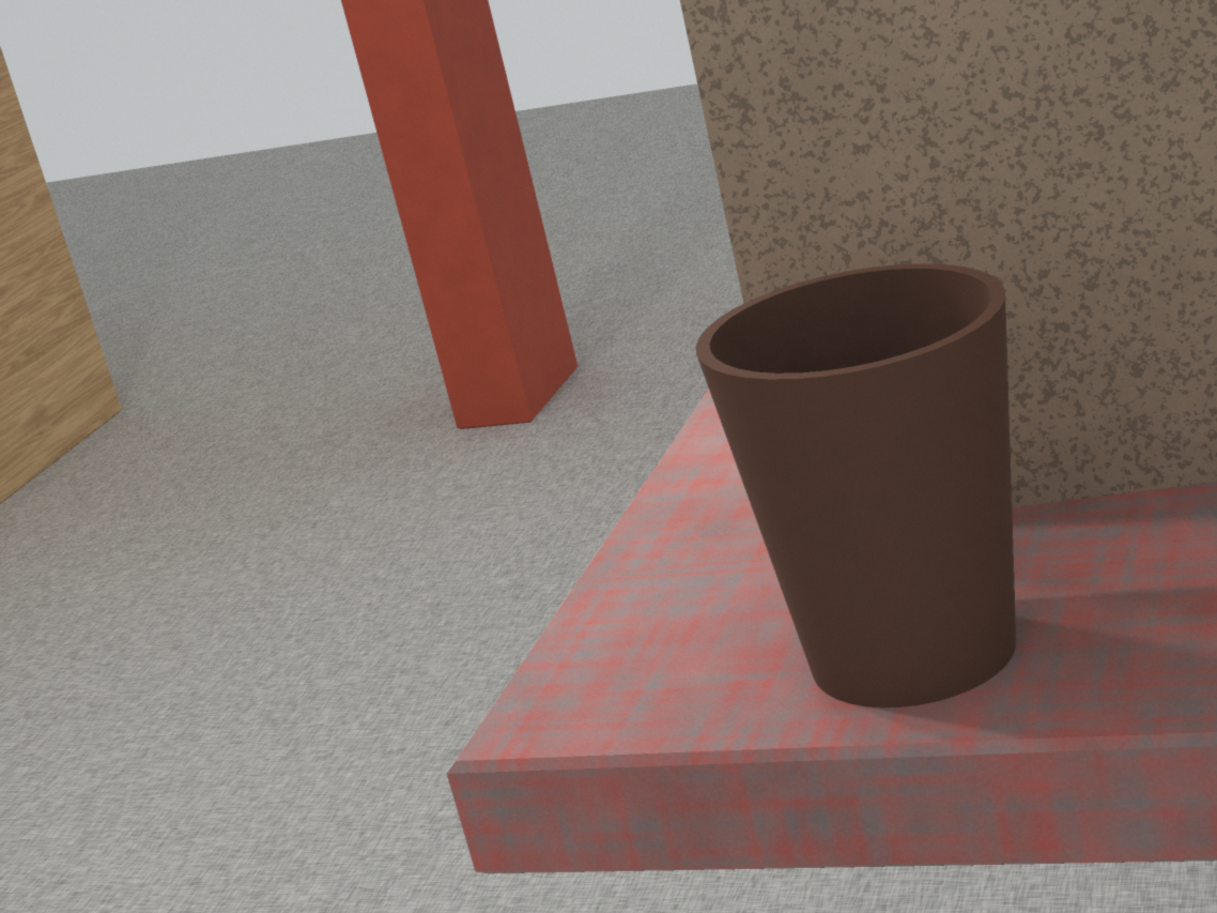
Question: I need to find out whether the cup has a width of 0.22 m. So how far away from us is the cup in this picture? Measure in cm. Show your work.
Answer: Physical size ~ 5.5 cm
Edge pixels: (746, 490), (1011, 482)
Size in the image = sqrt((1011 - 746)**2 + (490 - 482)**2) = 265 px
Focal length ~ 2070 px
Depth = focal length * physical size / size in the image = 2070 * 5.5 / 265 = 43.0 cm
